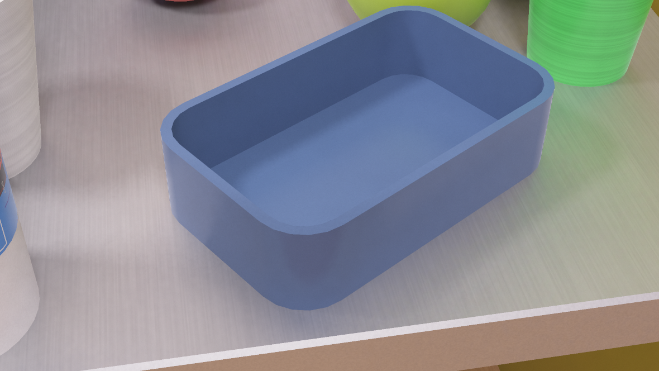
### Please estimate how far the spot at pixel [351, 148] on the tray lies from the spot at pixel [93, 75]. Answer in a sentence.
A string stretched from the spot at pixel [351, 148] on the tray to the spot at pixel [93, 75] would measure 5.5 in.

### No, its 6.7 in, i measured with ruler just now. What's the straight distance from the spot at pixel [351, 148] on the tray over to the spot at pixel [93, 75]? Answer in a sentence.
Between the spot at pixel [351, 148] on the tray and the spot at pixel [93, 75], the distance is 6.7 in.

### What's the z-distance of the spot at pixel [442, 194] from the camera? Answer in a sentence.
The spot at pixel [442, 194] is at a depth of 17.9 in.

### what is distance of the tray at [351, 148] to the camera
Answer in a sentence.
Seen from the camera, the tray at [351, 148] lies at a depth of 20.4 in.

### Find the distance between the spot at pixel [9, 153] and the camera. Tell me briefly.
The depth of the spot at pixel [9, 153] is 19.4 in.

